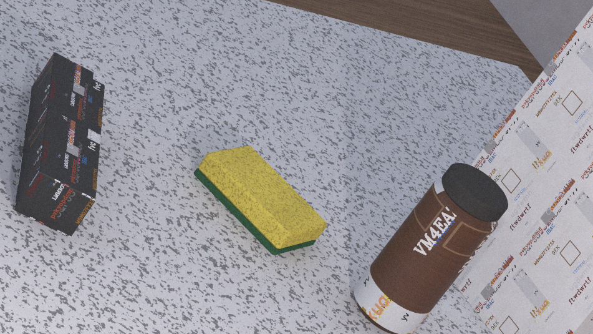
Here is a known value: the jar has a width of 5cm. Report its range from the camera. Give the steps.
Physical size ≈ 5.0 cm, as given
Edges: (400, 226), (460, 272)
Size in pixels = sqrt((460 - 400)^2 + (272 - 226)^2) = 76 px
Focal length ≈ 2180 px
Depth = focal length * physical size / size in pixels = 2180 * 5.0 / 76 = 143.4 cm
